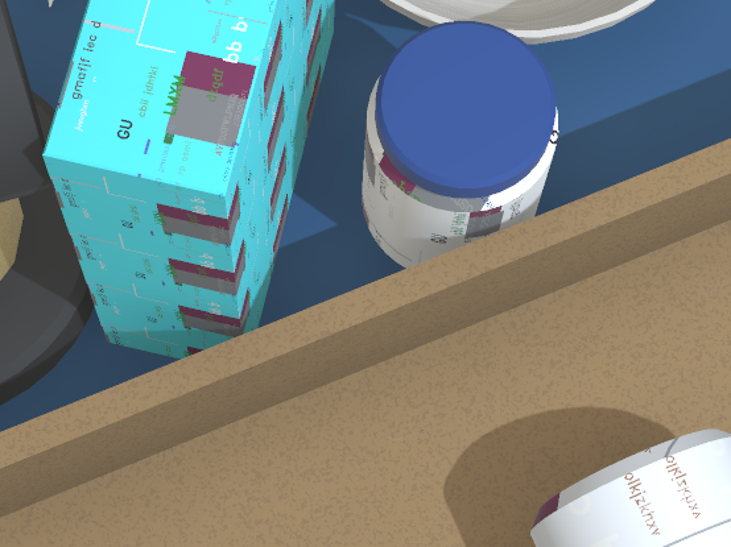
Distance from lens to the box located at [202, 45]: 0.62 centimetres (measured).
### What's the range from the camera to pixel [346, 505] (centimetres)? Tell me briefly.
Approximately 83.4 centimetres.

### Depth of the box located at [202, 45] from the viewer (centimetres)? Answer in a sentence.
About 65.7 centimetres, going by the photo. Is 0.62 centimetres a typo?

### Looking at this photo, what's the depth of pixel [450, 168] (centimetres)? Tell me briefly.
Somewhere near 76.1 centimetres.

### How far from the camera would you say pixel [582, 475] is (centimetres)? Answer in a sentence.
The camera is 84 centimetres from pixel [582, 475].

